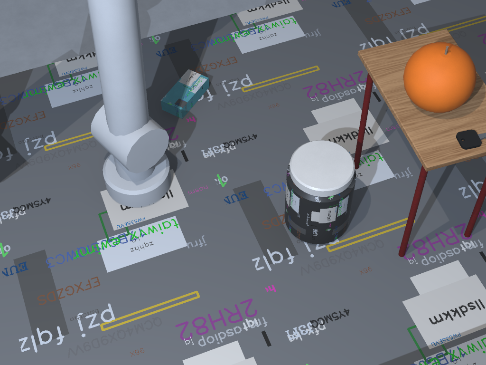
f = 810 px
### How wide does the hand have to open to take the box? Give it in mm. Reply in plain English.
Looks like 40 millimetres.

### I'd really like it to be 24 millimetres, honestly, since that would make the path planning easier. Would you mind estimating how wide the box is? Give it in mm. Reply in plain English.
Roughly 40 millimetres.

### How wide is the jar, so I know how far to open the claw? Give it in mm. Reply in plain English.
Something like 80 millimetres.

